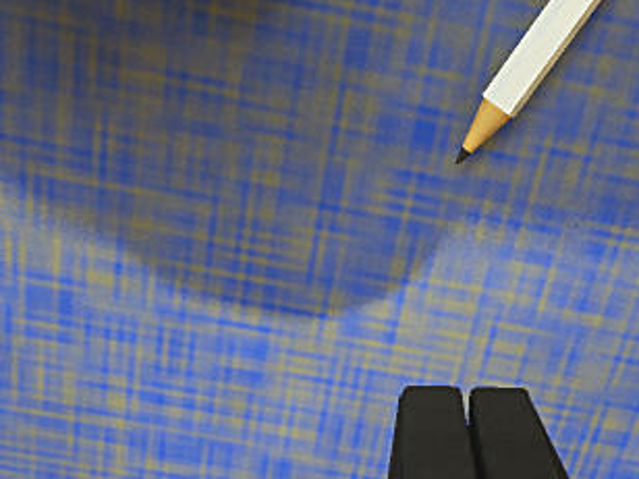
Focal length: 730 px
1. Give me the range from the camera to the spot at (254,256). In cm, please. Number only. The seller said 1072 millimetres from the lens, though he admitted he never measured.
18.6
